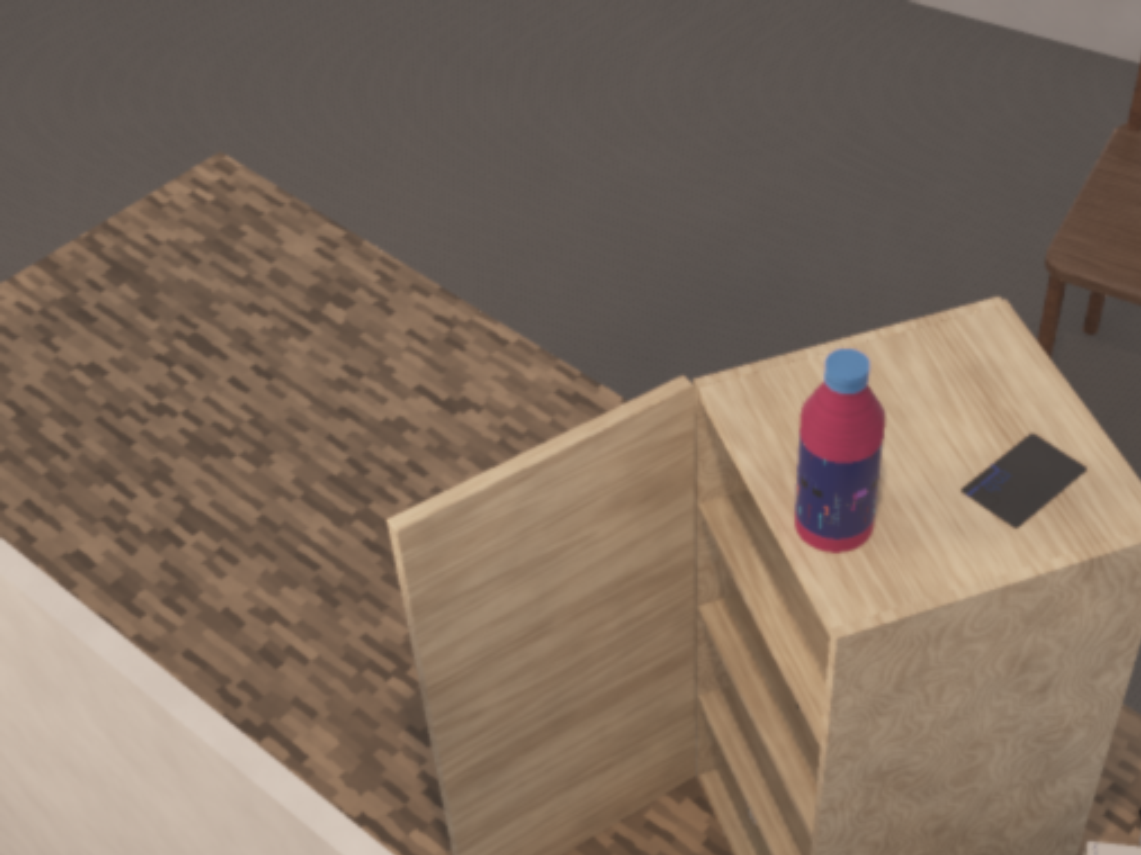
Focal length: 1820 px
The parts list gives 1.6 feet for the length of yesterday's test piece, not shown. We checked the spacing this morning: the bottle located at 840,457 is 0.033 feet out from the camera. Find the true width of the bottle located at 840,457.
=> Approximately 0.2 feet.
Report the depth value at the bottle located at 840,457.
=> About 4 feet, going by the photo. Is 0.033 feet a typo?
